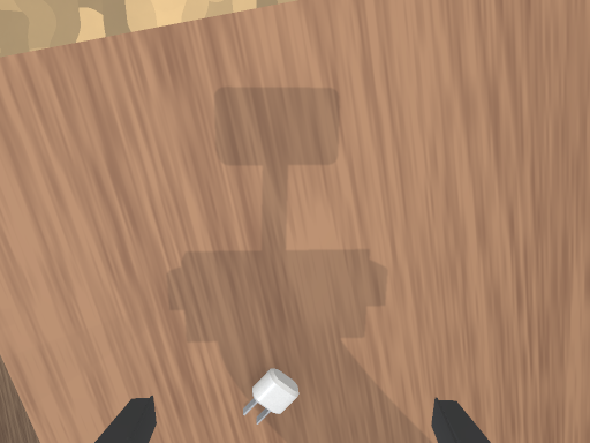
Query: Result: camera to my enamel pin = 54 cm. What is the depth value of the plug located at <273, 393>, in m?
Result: 0.301 meters
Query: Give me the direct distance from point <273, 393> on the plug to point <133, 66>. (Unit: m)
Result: 0.234 meters
